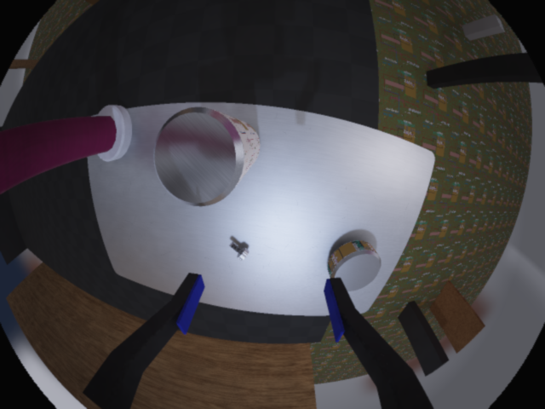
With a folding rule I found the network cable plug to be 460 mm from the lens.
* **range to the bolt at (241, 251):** 260 mm
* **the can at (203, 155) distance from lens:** 103 mm
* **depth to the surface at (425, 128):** 873 mm
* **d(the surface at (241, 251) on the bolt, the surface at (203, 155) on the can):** 185 mm
